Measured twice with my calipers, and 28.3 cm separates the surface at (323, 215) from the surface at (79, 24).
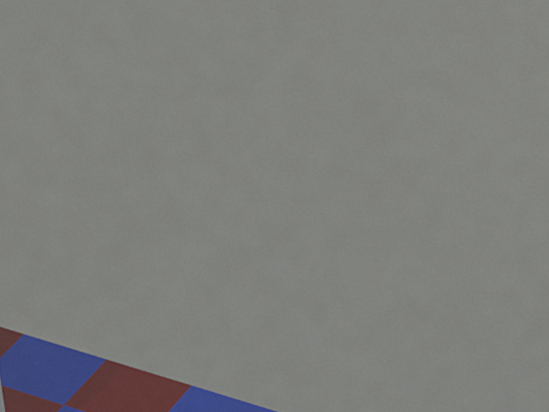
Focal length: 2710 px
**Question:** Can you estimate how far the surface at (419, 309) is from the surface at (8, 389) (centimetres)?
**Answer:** 90.7 cm

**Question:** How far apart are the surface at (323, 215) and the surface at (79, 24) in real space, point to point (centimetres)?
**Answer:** 28.3 cm

